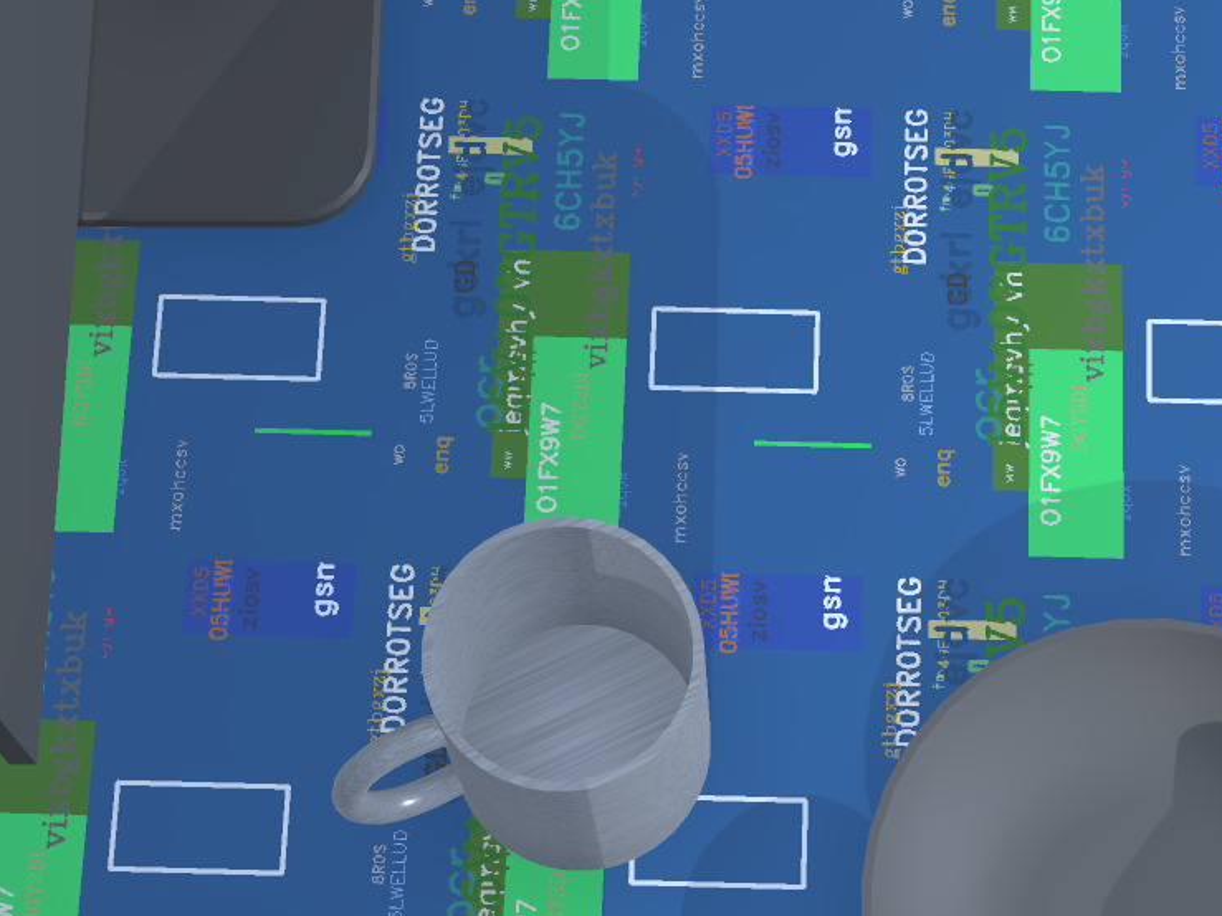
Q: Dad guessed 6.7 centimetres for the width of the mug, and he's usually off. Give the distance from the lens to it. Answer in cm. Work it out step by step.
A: Actual size ≈ 8.8 cm
Edge pixels: (422, 658), (710, 726)
Size in the image = √((710 - 422)² + (726 - 658)²) = 296 px
Focal length ≈ 3770 px
Distance = focal length · actual size / size in the image = 3770 · 8.8 / 296 = 112.1 cm
